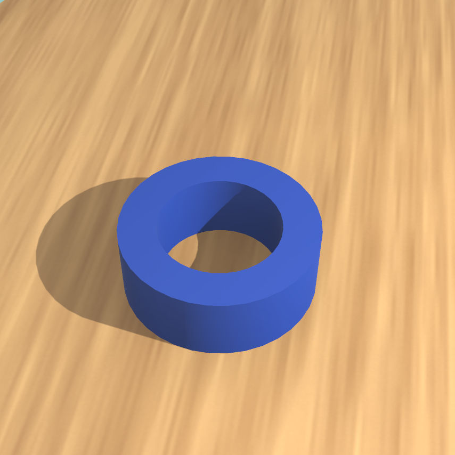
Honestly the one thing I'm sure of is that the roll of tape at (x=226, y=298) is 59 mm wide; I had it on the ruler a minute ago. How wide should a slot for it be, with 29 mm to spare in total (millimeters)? That would be 88 mm.
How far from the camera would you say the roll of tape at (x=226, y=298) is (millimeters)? The camera is 227 mm from the roll of tape at (x=226, y=298).
